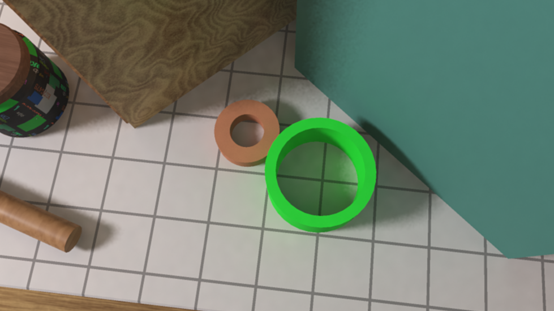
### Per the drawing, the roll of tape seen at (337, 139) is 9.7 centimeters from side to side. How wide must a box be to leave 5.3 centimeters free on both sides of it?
20.3 centimeters

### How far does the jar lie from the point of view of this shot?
42.5 centimeters

